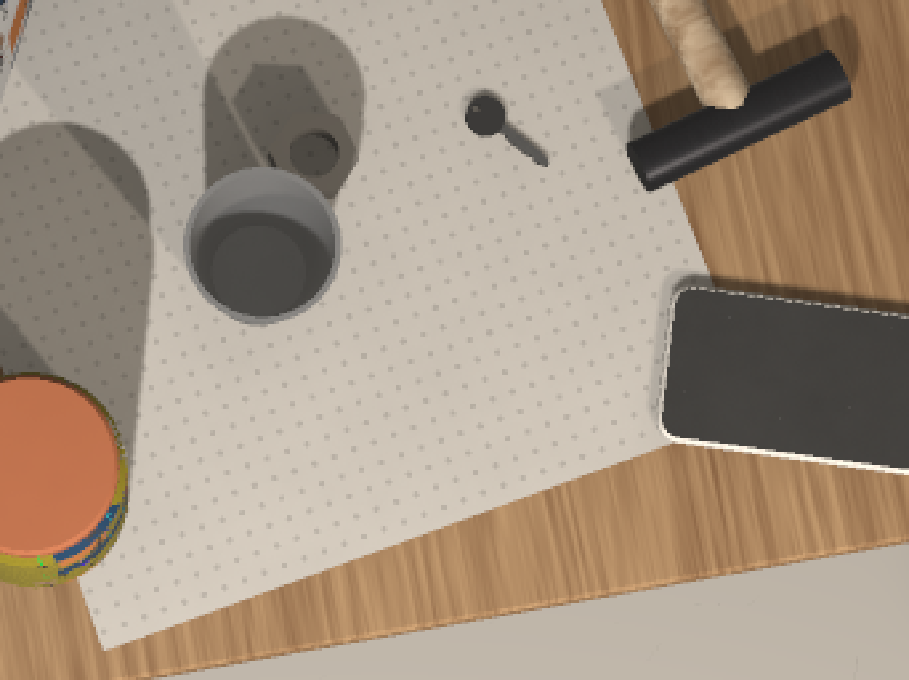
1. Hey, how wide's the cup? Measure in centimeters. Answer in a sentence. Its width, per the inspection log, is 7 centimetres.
The width of the cup is 7 centimetres.
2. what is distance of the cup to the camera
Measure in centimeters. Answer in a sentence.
The camera is separated from the cup by 196 centimetres.
